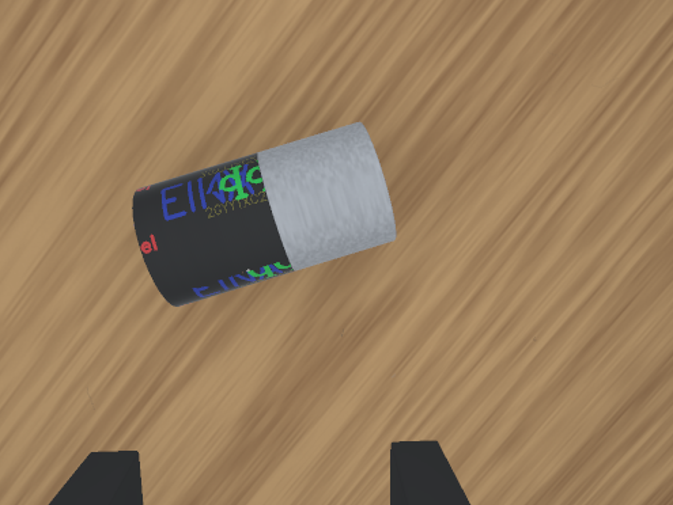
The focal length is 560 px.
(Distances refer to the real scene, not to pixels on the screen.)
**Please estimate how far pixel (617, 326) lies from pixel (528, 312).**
31 mm

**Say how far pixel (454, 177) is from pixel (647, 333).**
84 mm

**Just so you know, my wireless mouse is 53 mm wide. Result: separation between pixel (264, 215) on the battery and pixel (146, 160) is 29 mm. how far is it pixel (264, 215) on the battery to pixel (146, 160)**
29 mm

